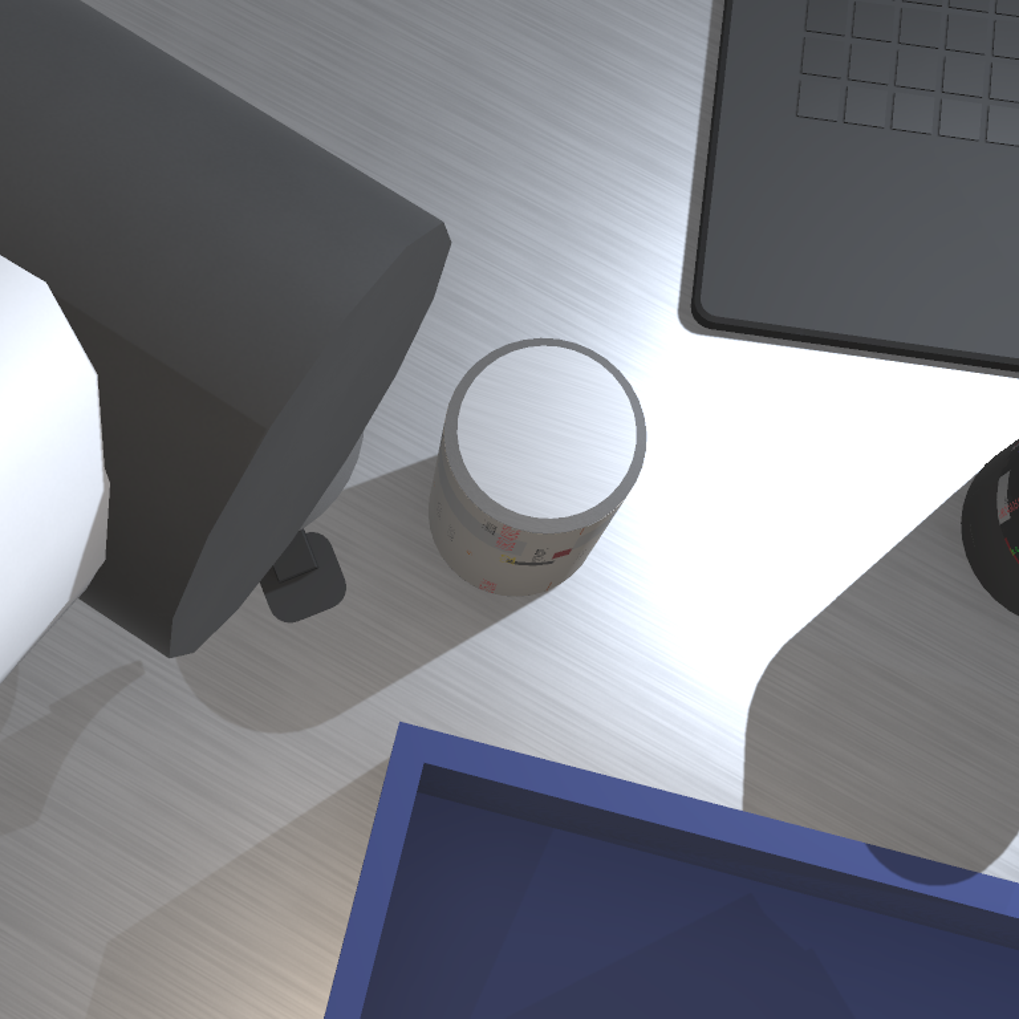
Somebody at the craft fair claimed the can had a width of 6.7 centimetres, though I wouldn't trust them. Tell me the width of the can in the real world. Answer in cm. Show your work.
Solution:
Depth ≈ 58.5 cm
Opposite edges: (447, 412), (611, 518)
Size in pixels = √((611 - 447)² + (518 - 412)²) = 195 px
Focal length ≈ 1810 px
Real size = depth × size in pixels / focal length = 58.5 × 195 / 1810 = 6.3 cm
